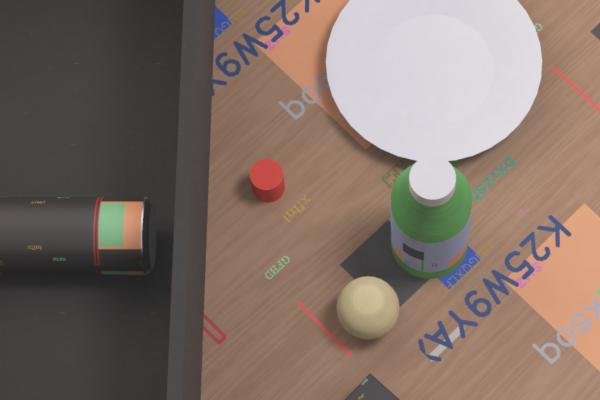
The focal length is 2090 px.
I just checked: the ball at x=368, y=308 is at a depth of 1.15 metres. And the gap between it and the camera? 1.15 metres.
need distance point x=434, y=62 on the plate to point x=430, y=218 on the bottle Roughly 0.15 metres.
